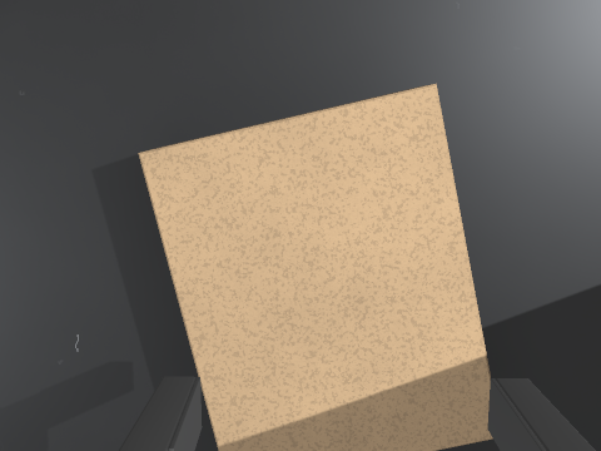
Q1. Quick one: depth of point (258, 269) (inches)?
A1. Estimated at 10.2 in.

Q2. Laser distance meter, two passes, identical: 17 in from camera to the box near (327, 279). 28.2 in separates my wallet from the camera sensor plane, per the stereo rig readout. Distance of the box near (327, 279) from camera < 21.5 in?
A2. Yep

